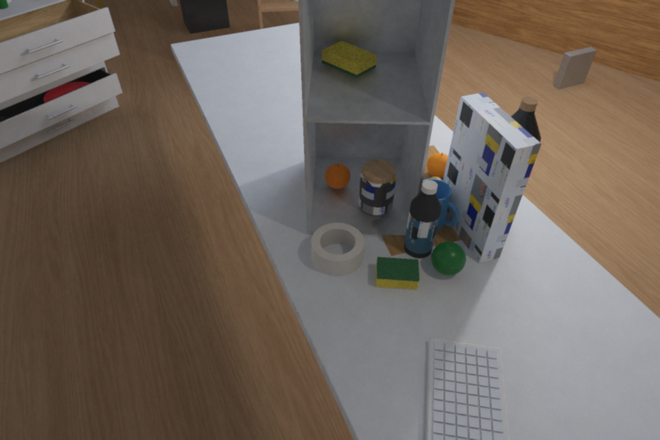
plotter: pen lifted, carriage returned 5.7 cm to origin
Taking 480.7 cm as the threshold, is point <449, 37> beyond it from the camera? No
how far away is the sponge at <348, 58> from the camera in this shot It's roughly 102.3 cm from the lens.
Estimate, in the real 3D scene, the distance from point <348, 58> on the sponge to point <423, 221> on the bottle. Straight line: 37.4 cm.
